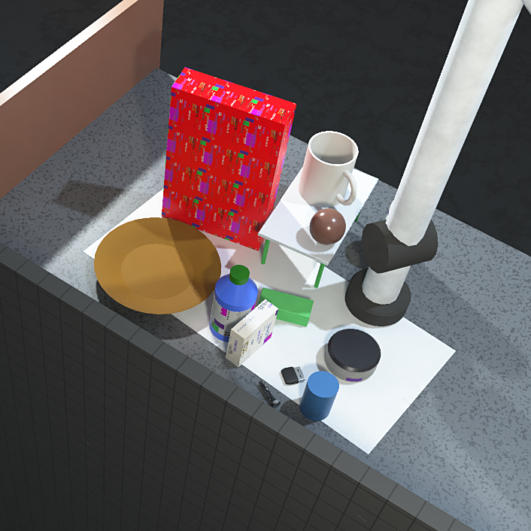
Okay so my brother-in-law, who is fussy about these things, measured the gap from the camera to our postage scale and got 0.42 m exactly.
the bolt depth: 1.4 m
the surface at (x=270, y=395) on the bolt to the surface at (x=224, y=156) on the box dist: 0.4 m
